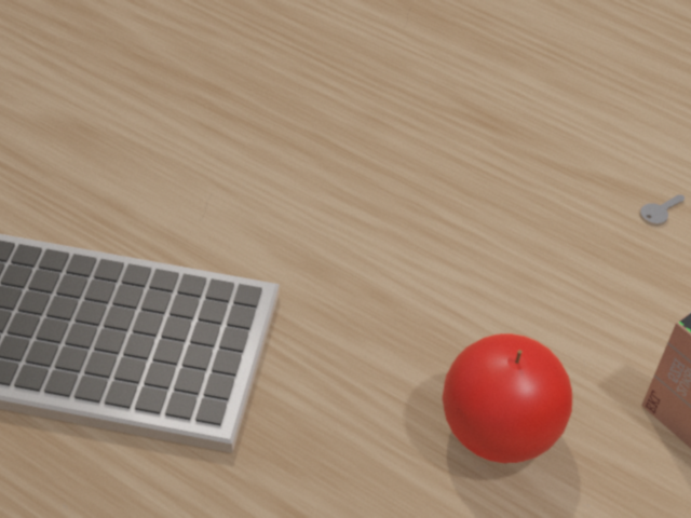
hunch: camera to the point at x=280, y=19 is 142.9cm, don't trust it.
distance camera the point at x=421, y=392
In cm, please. 78.7cm
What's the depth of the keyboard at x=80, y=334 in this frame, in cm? 78cm
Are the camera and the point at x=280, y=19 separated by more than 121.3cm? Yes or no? no
